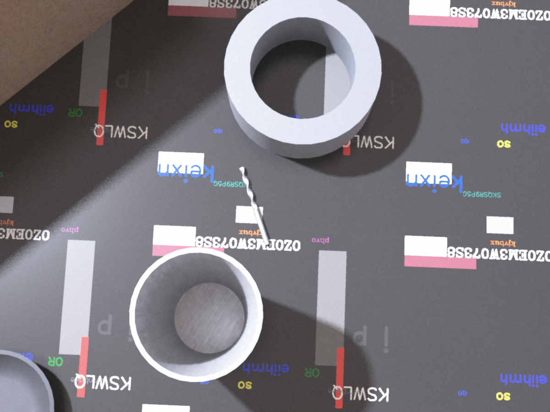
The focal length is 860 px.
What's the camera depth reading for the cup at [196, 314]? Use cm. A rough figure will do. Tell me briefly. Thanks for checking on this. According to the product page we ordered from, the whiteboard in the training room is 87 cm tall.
Roughly 63 cm.
